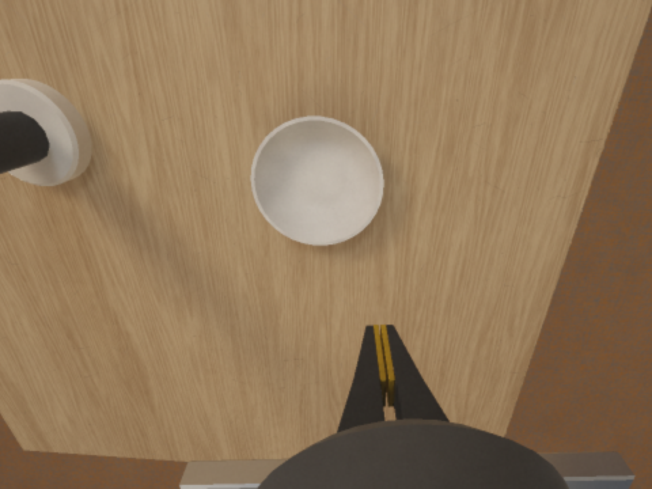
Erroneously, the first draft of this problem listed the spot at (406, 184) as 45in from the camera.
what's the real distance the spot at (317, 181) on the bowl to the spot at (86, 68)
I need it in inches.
8.4in.
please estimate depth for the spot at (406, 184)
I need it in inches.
12.8in.
